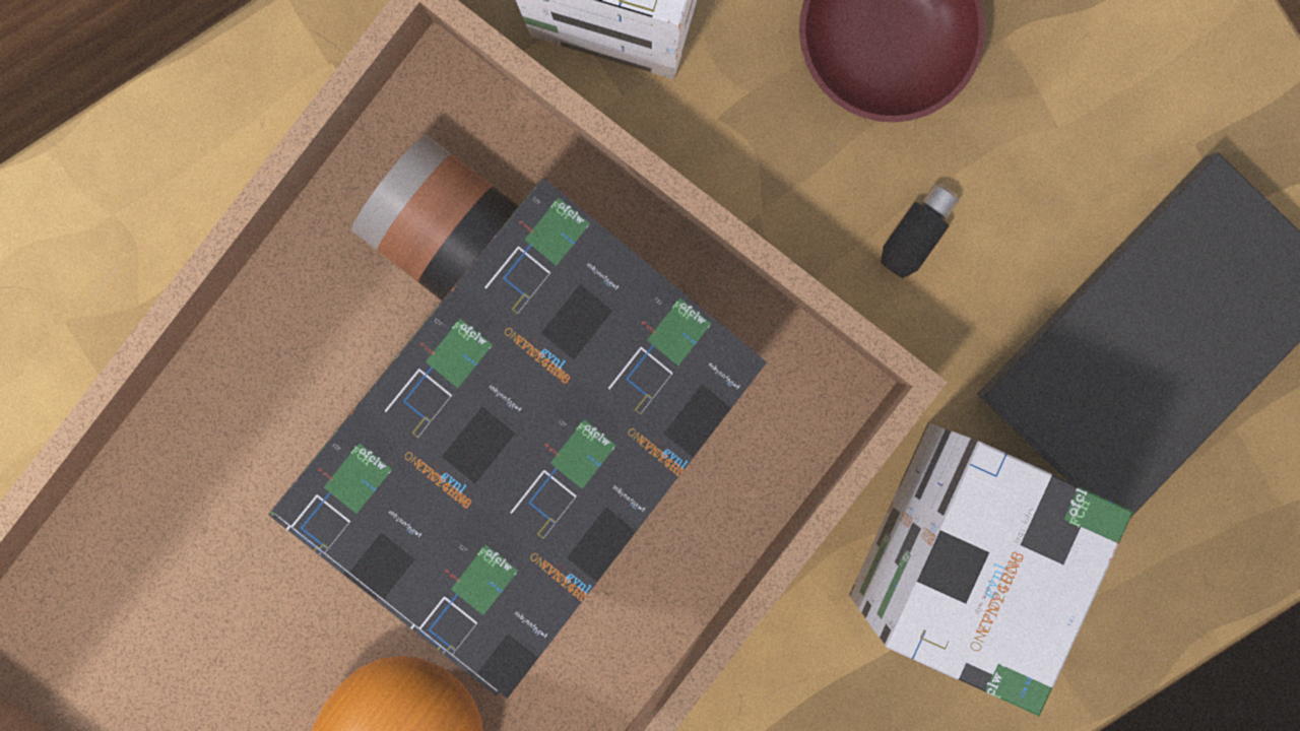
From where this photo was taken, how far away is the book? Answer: 1052 millimeters.
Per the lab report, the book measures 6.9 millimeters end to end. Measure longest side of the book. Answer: About 188 millimeters, going by the photo. Is 6.9 millimeters a typo?
